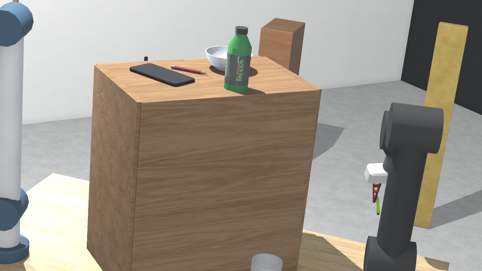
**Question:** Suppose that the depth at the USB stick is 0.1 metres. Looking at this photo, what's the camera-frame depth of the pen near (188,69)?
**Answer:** 2.19 metres

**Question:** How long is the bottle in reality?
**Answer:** 0.15 metres

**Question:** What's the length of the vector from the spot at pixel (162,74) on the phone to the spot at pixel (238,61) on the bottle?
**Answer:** 0.2 metres

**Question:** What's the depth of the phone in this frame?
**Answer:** 2.13 metres

